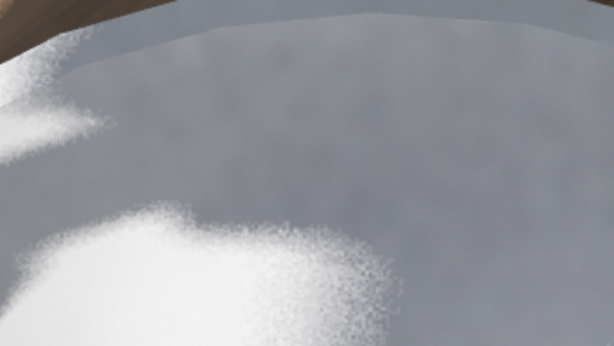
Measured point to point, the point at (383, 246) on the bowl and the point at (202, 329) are 33 mm apart.
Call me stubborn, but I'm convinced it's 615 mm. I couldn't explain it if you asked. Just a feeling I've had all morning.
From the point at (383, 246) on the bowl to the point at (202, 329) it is 33 mm.
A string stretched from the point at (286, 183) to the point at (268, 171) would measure 3 mm.
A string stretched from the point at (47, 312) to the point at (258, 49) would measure 60 mm.
